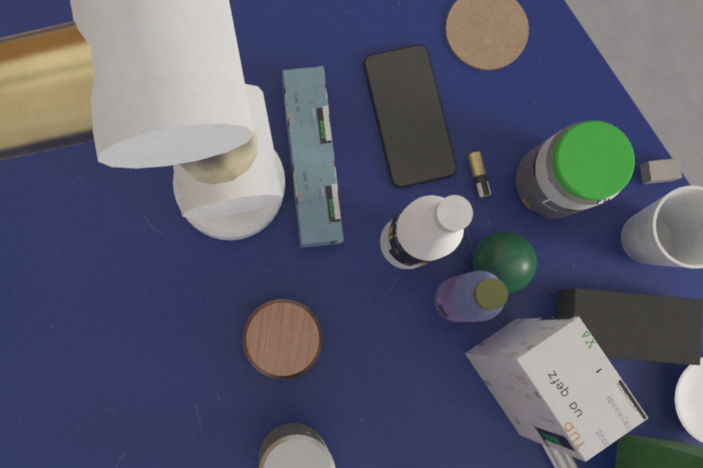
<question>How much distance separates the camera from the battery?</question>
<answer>0.919 m</answer>
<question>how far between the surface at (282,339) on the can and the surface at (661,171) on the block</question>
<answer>0.457 m</answer>
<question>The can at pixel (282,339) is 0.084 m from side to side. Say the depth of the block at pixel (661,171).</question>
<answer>0.922 m</answer>
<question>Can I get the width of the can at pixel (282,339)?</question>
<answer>0.084 m</answer>
